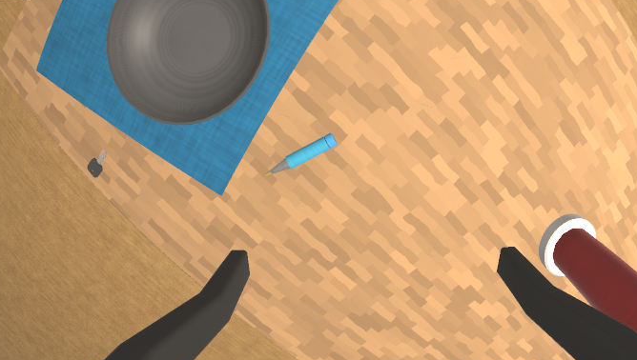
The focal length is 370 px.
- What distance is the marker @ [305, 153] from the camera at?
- 41 cm
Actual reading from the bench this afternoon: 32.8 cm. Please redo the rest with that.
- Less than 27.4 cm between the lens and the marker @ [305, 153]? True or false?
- False
